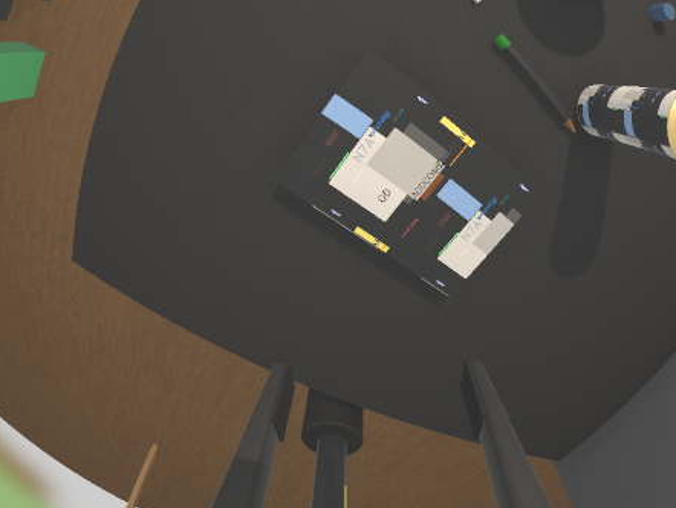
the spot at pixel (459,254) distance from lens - 31.7 cm
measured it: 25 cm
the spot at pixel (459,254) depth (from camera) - 25 cm
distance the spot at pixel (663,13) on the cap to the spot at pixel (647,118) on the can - 14.7 cm
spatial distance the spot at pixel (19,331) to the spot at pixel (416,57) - 216.7 cm
